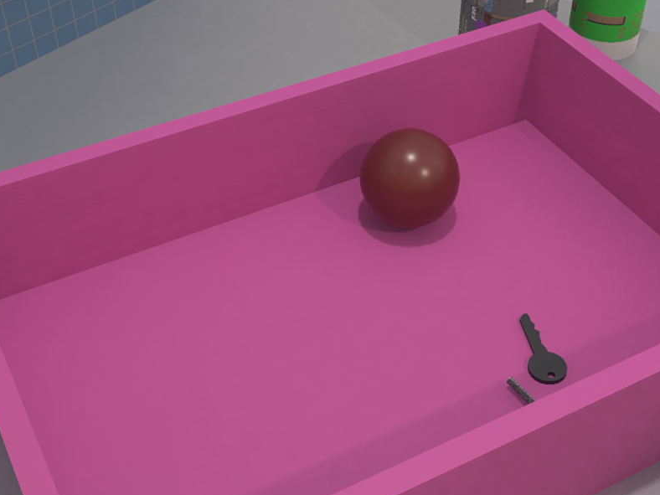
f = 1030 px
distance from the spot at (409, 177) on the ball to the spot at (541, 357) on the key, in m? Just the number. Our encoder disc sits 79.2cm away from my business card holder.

0.119

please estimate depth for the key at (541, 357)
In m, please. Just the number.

0.516

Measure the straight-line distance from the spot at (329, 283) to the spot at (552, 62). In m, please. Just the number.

0.2

